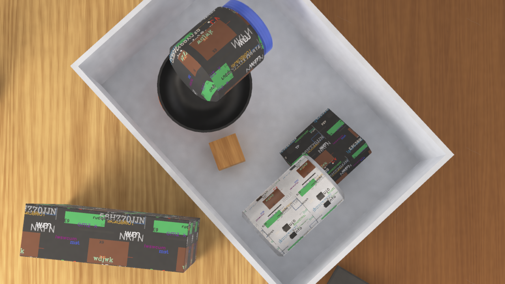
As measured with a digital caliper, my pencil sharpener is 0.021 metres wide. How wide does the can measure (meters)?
0.072

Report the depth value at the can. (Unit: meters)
1.09

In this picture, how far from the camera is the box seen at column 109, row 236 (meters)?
1.008

